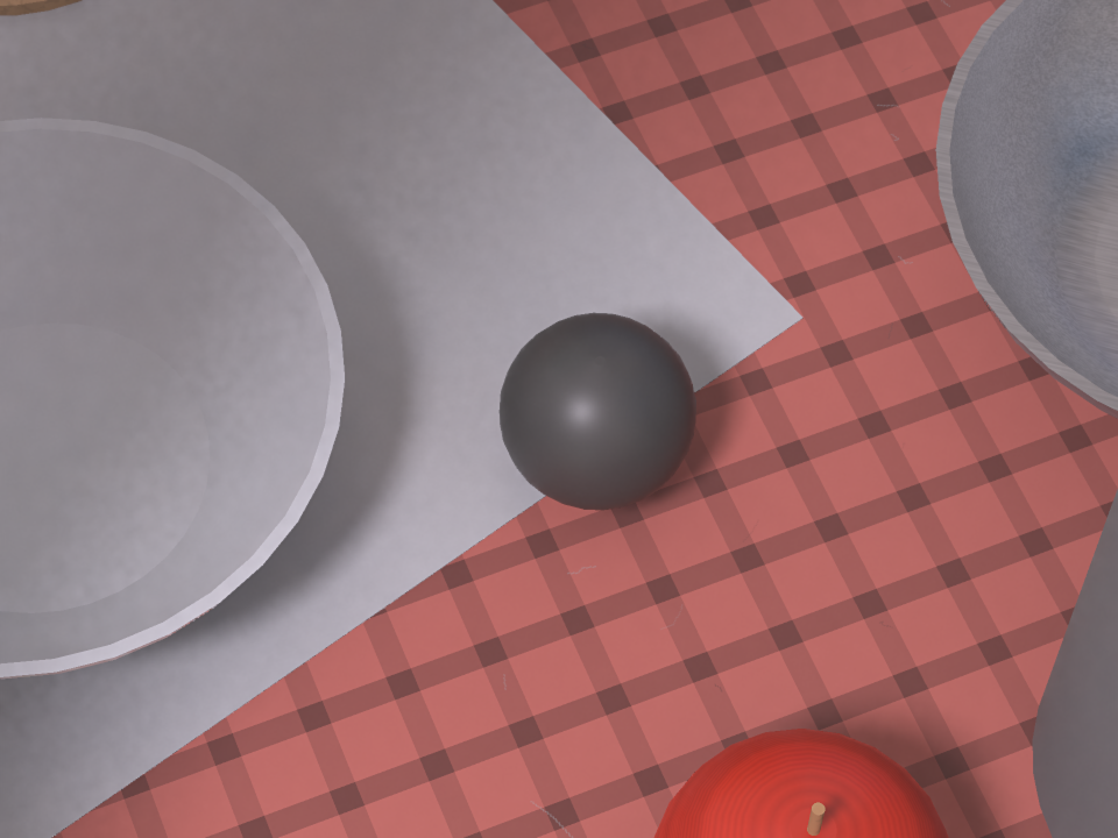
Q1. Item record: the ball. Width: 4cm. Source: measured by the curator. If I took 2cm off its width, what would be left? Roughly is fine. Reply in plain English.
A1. That comes to 2cm.

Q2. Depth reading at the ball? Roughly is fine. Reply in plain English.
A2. It's 59cm away.

